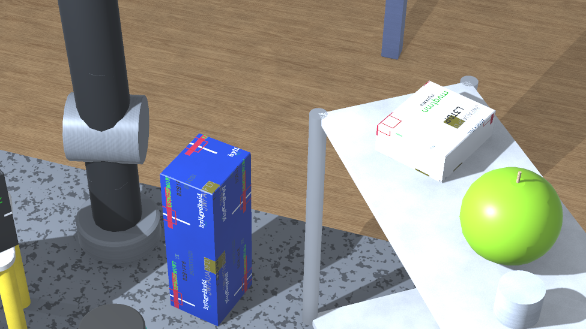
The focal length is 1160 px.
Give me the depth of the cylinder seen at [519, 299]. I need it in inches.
34.2 inches.
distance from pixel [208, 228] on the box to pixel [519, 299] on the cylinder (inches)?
15.4 inches.
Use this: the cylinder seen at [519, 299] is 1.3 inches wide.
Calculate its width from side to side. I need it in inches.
1.3 inches.
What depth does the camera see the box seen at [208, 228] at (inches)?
44.8 inches.
